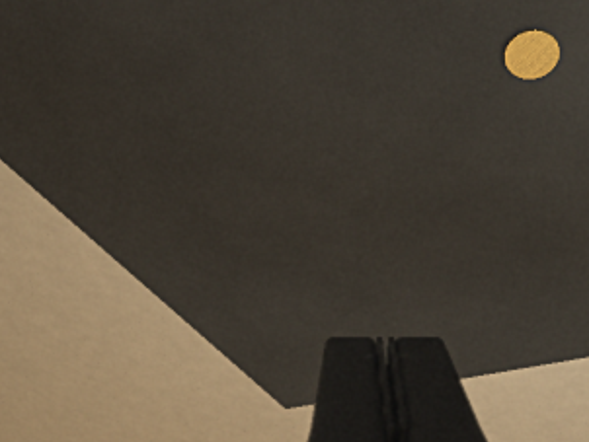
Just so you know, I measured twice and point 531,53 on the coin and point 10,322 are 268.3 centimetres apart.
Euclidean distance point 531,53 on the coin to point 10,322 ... 268.3 centimetres.
